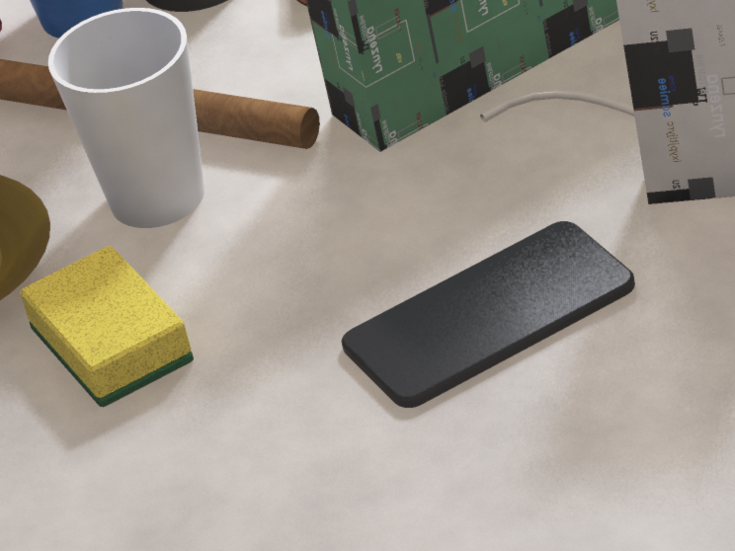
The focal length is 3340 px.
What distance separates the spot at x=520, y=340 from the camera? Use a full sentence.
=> Measured from the camera, the spot at x=520, y=340 is 1.81 m away.
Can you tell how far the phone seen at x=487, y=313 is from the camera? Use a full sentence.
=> The depth at the phone seen at x=487, y=313 is 1.83 m.
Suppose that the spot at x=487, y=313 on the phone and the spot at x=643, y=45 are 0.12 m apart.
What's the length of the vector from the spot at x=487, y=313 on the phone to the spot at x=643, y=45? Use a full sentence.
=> The Euclidean distance from the spot at x=487, y=313 on the phone to the spot at x=643, y=45 measures 0.12 m.
